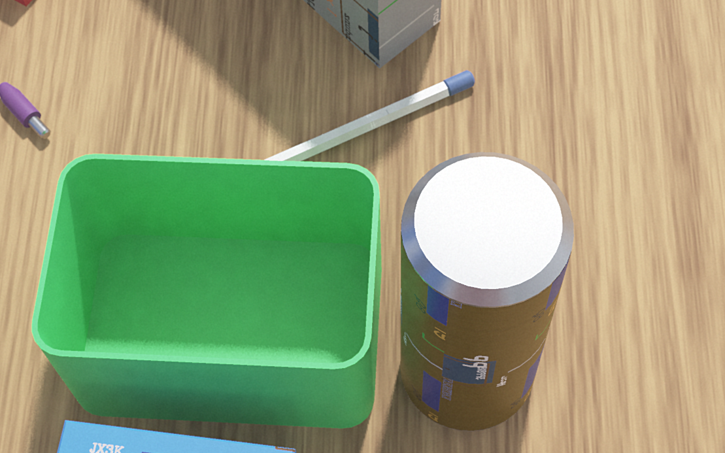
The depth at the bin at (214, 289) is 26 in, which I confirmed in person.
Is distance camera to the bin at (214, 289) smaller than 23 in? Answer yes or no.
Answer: no
